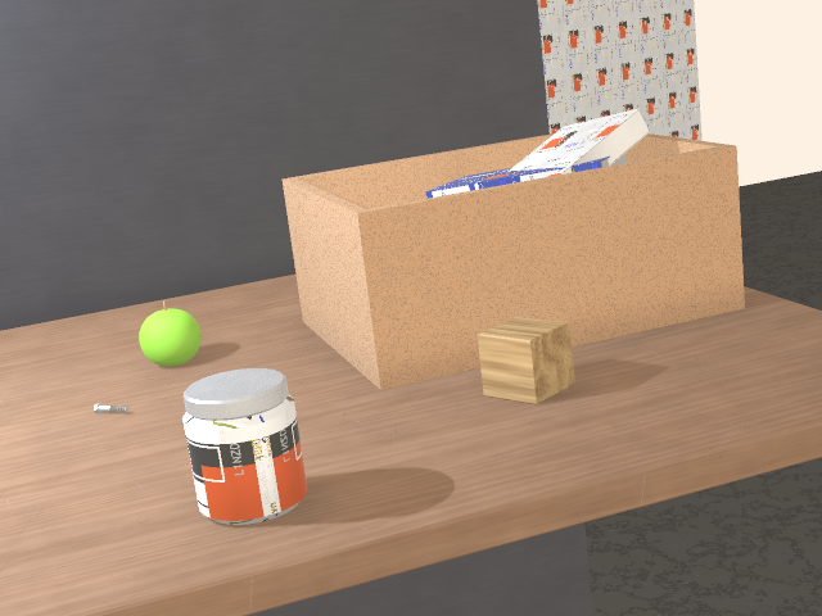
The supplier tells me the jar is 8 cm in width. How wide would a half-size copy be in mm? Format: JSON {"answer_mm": 40}
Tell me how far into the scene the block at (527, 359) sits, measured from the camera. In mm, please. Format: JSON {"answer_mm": 1035}
